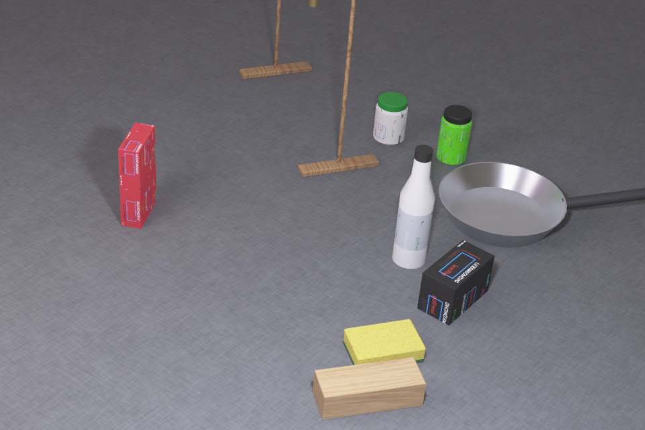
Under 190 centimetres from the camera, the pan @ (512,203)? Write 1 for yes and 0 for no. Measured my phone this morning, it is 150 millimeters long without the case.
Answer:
0
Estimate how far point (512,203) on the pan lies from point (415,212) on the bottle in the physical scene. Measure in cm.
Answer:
32
